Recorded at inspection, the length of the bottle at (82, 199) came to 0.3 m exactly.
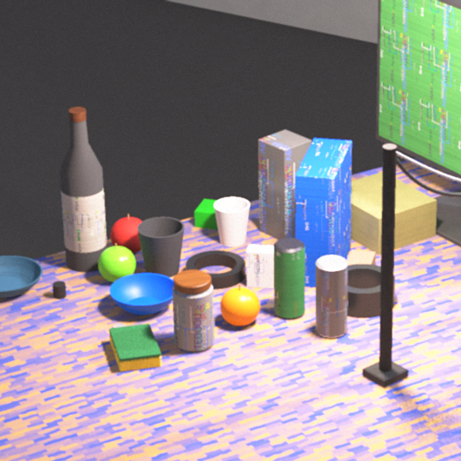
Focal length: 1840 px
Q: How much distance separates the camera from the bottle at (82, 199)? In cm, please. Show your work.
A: Actual size: about 30.0 cm, as given
Opposite edges: (77, 107), (87, 271)
Apparent size = sqrt((87 - 77)^2 + (271 - 107)^2) = 164 px
Depth = focal length * actual size / apparent size = 1840 * 30.0 / 164 = 336.6 cm
